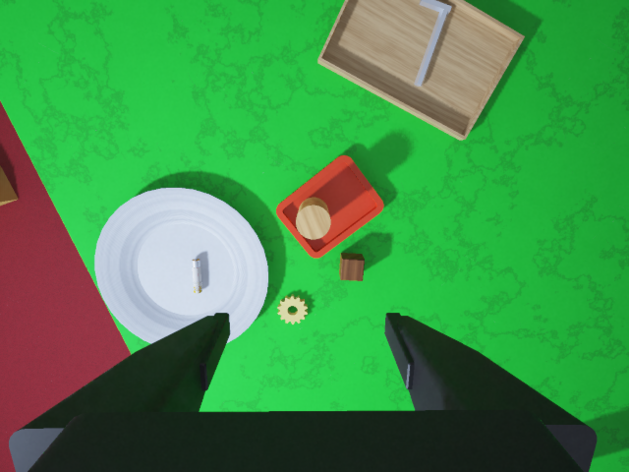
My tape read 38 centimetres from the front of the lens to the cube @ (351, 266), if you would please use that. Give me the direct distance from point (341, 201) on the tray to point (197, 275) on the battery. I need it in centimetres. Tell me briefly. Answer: 18.3 centimetres
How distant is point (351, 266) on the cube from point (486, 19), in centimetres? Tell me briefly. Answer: I get 27.4 centimetres.
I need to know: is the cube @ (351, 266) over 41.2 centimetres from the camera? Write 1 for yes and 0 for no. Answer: 0
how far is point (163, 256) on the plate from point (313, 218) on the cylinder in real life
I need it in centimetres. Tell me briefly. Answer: Straight line: 18.8 centimetres.
